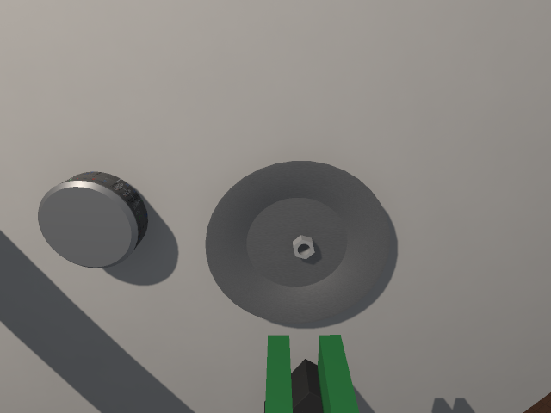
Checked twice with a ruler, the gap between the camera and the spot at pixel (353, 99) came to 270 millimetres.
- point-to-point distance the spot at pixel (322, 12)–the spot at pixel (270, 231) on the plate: 184 millimetres
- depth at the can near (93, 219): 271 millimetres
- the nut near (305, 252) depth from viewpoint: 313 millimetres
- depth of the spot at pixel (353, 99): 270 millimetres
